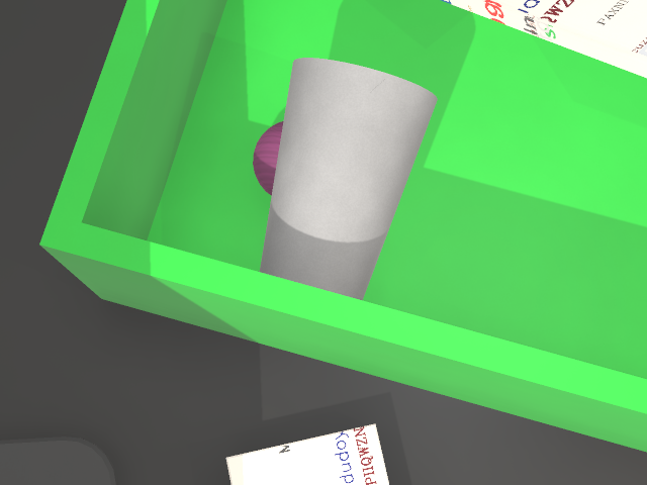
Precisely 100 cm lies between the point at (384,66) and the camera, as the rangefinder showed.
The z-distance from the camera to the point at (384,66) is 100 cm.
